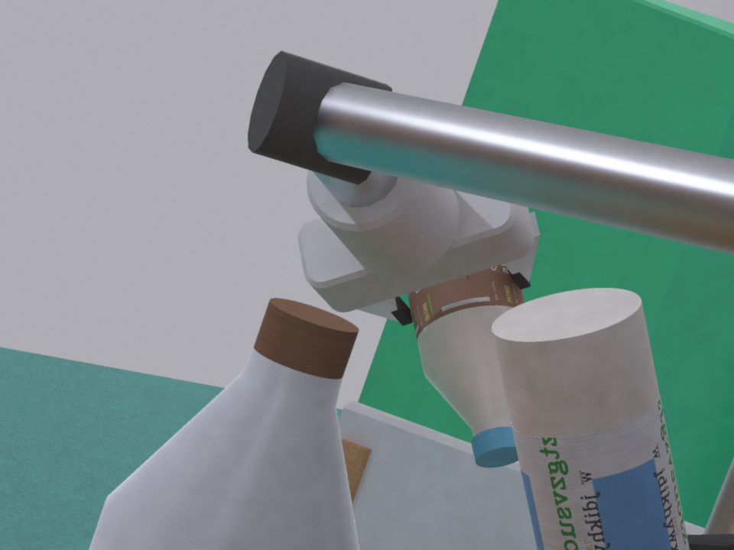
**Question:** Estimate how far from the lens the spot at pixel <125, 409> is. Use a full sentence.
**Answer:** Relative to the camera, the spot at pixel <125, 409> sits at a depth of 5.728 metres.

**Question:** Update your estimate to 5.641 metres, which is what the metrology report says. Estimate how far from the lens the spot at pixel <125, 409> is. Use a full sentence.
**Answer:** The range from the camera to the spot at pixel <125, 409> is 5.641 metres.

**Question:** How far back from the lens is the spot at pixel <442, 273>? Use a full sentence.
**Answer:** The distance from the camera to the spot at pixel <442, 273> is 1.517 metres.

